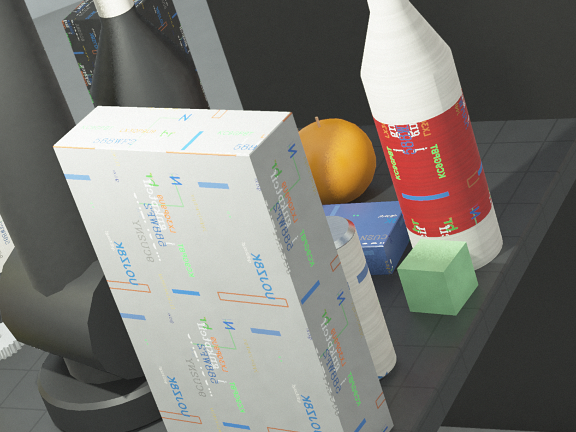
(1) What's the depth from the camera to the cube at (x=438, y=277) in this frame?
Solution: I'd estimate 1.5 m.
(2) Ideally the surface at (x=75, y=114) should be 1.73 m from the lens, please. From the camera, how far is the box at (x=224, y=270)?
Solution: It's roughly 1.32 m from the lens.
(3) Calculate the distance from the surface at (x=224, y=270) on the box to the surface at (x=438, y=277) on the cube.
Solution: Straight line: 0.25 m.
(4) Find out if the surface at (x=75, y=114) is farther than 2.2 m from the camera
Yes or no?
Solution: yes
